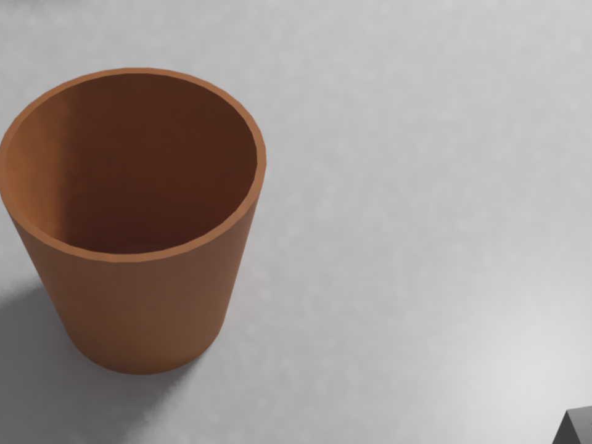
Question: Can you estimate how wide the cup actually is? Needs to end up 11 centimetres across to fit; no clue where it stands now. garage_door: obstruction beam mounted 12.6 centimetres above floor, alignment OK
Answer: 8.2 centimetres

